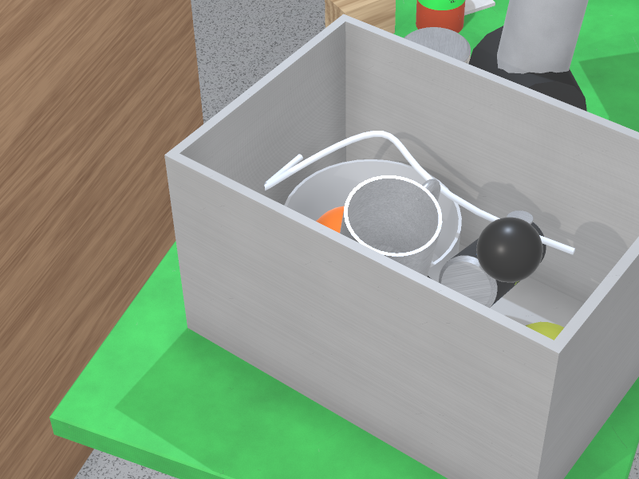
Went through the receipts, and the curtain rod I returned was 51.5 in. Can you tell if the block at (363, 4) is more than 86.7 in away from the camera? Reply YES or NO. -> NO.
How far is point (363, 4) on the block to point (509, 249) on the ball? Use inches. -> 23.4
